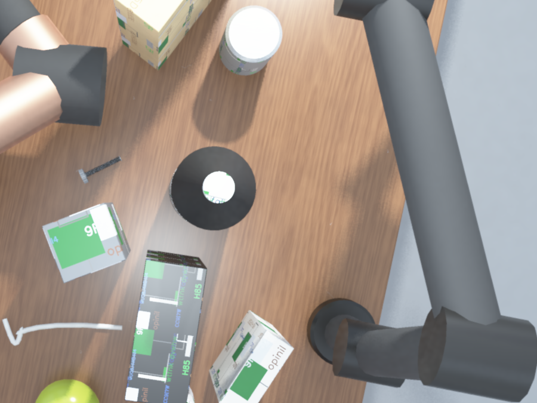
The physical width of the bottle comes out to 87 mm.
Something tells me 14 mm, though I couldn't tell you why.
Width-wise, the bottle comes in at 87 mm.
